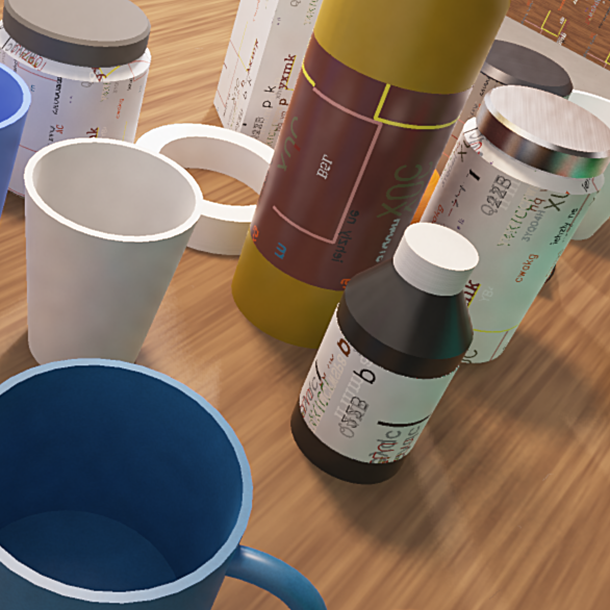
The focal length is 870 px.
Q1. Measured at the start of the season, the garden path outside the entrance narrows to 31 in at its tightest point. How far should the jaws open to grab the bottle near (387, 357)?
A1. 2.1 in.

